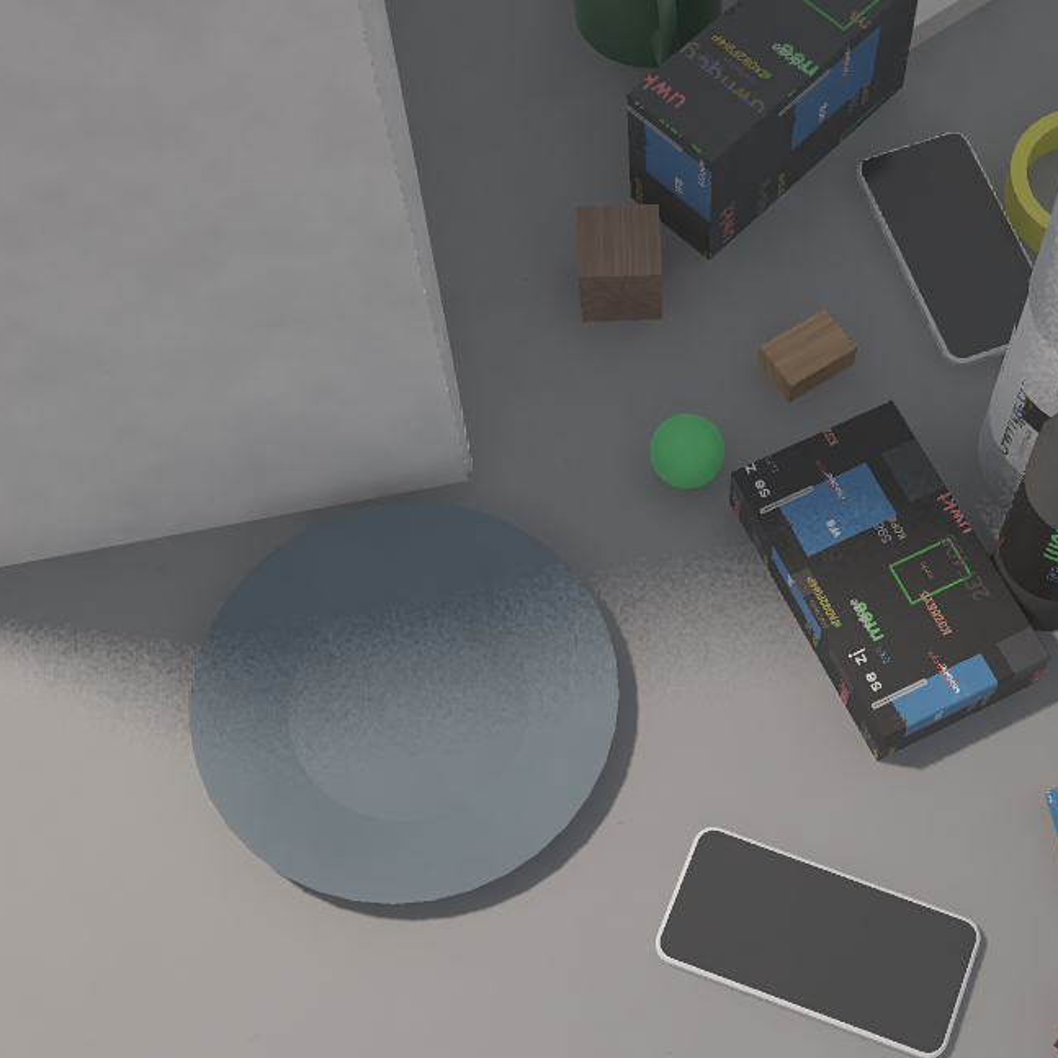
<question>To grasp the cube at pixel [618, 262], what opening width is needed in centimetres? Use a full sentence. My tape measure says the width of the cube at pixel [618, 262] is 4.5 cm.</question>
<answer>Measured across, the cube at pixel [618, 262] comes to 4.5 cm.</answer>
